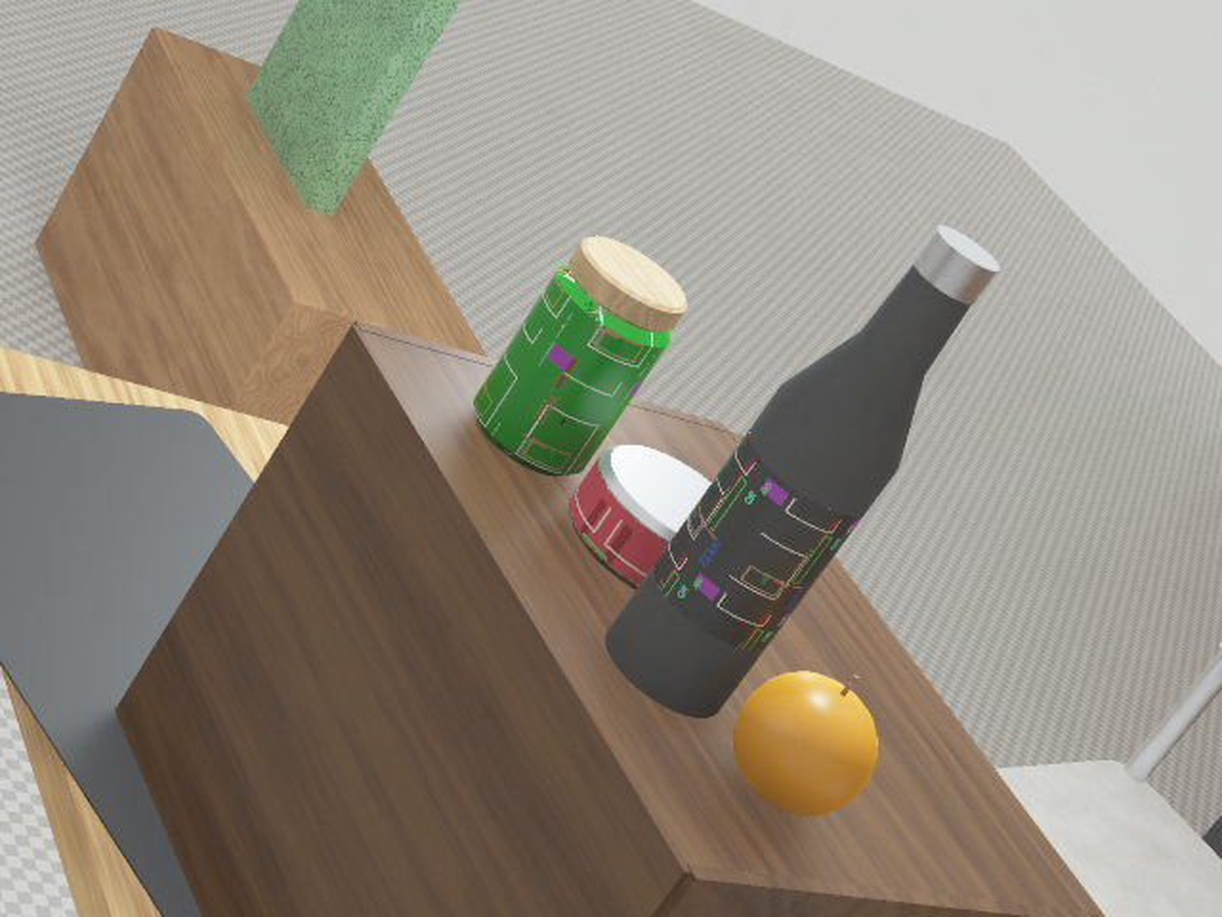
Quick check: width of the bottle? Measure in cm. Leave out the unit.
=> 5.8
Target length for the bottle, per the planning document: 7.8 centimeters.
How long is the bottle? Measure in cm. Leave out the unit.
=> 23.4
